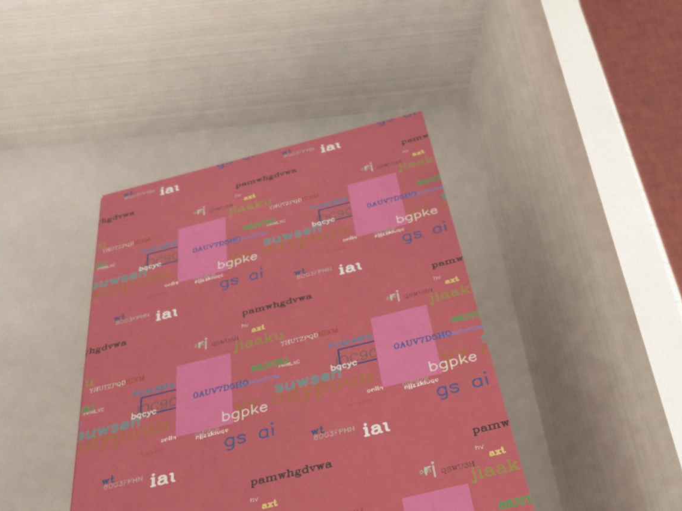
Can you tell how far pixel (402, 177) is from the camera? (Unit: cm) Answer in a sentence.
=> The depth is 31.8 centimetres.
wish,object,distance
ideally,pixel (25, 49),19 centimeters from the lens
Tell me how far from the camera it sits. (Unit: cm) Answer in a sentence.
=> Its depth is about 36 centimetres.
